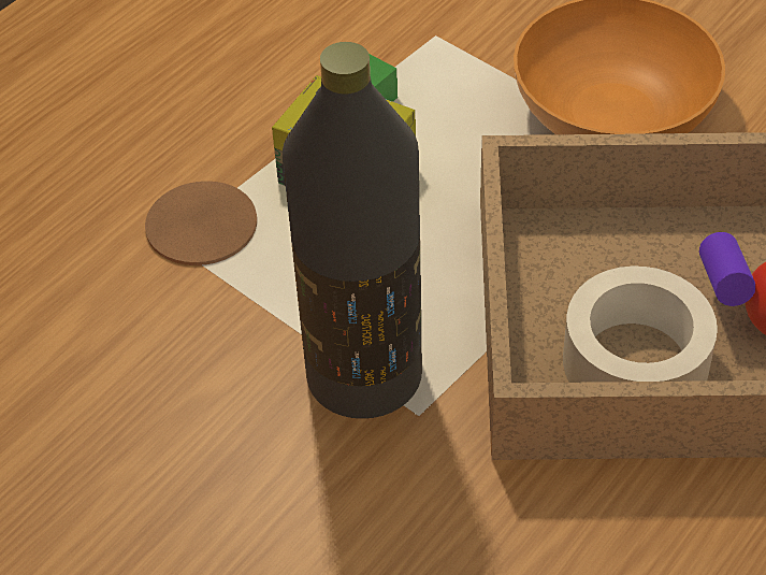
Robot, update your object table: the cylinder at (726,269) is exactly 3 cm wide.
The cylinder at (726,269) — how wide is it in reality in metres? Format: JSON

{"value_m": 0.03}

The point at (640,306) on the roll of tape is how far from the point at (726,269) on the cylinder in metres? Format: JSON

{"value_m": 0.076}

